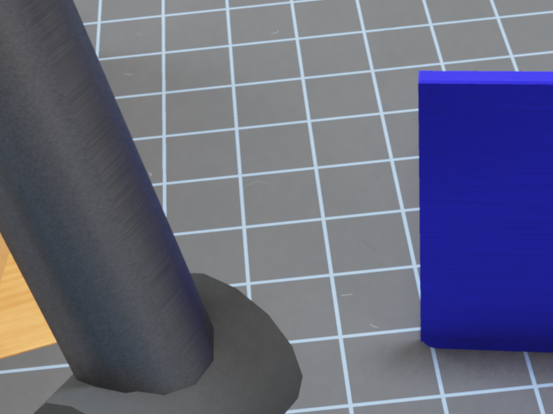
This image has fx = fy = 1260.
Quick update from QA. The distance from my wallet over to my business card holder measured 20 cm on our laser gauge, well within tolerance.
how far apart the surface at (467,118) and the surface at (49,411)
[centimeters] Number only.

24.4

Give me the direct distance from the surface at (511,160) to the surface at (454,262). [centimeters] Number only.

8.9

